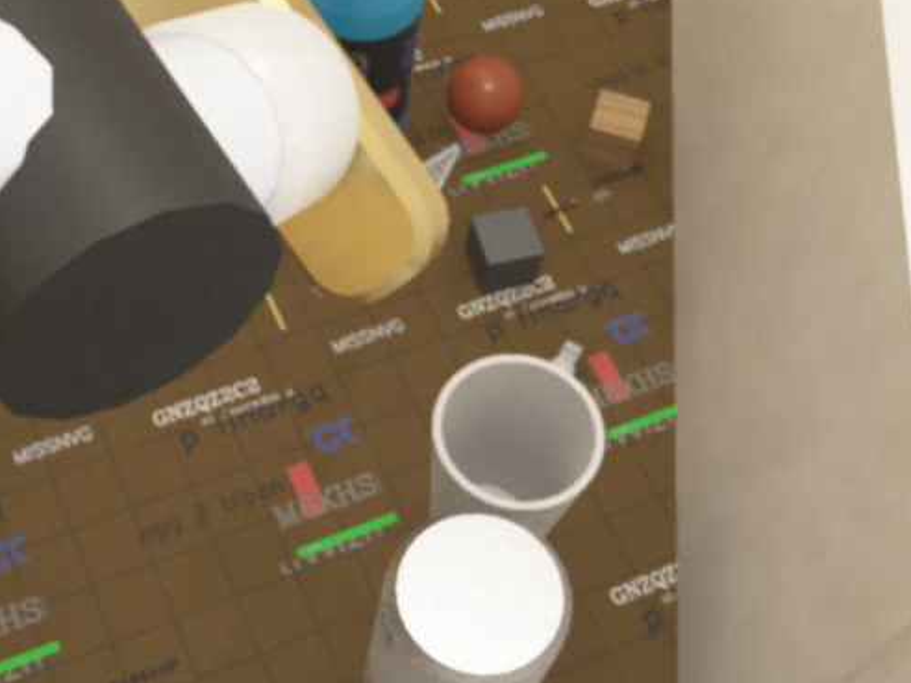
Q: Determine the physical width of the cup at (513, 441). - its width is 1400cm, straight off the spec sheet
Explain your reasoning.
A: 1400cm can't be right, so I'll go by the picture.
Depth ≈ 56.8 cm
Opposite edges: (433, 428), (599, 458)
Size in the image = sqrt((599 - 433)^2 + (458 - 428)^2) = 169 px
Focal length ≈ 1450 px
Actual size = depth * size in the image / focal length = 56.8 * 169 / 1450 = 6.6 cm
